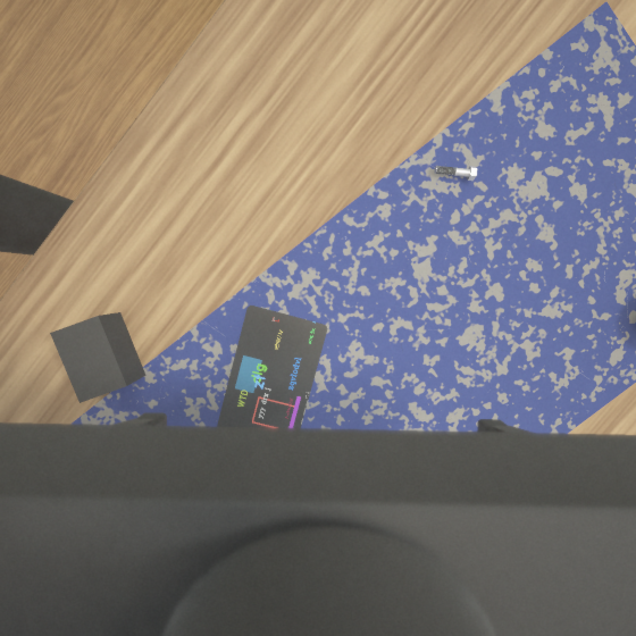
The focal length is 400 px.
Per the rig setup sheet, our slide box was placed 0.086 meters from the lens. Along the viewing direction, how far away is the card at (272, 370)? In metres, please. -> 0.265 meters
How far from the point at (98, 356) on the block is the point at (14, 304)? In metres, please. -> 0.079 meters
